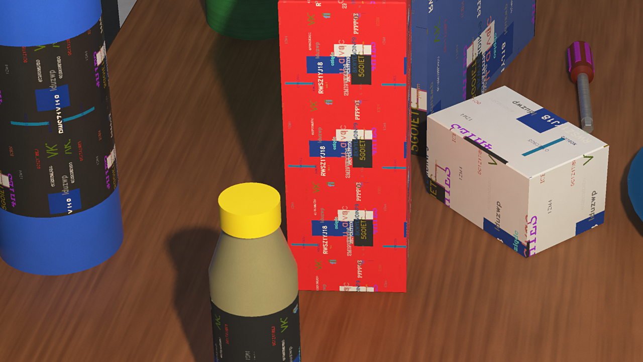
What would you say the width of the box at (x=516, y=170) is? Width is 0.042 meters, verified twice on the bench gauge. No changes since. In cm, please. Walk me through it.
Real size = 4.2 cm (from the question)
No estimate is needed, so the answer is 4.2 cm.
